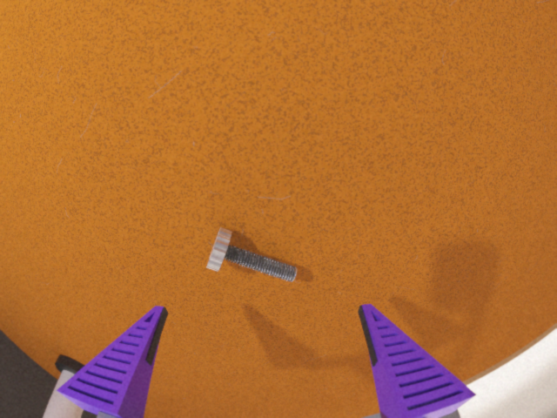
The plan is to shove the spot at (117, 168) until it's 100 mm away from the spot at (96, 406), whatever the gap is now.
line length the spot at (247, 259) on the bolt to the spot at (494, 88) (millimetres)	178
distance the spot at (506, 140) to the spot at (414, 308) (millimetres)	151
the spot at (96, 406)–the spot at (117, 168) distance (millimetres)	121
